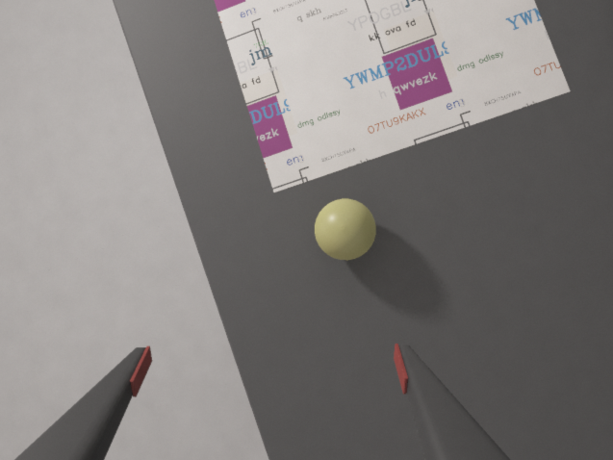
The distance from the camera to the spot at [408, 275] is 318 mm.
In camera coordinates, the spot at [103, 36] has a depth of 1247 mm.
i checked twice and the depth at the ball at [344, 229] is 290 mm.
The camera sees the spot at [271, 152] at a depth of 341 mm.
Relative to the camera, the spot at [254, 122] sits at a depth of 344 mm.
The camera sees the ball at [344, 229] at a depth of 290 mm.
